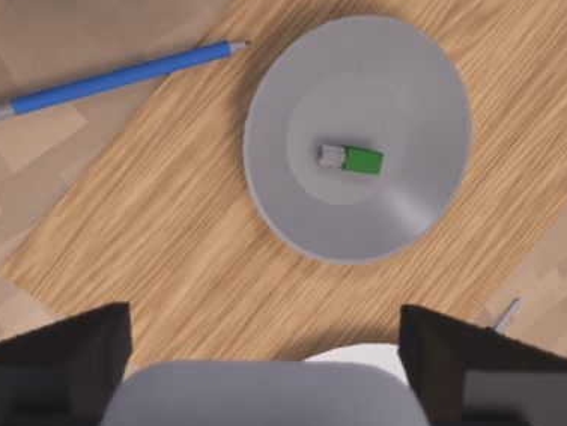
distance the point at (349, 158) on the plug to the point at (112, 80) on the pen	0.142 m
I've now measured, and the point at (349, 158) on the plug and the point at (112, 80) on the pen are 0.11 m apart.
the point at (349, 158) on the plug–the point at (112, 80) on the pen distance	0.11 m
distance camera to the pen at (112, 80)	0.213 m
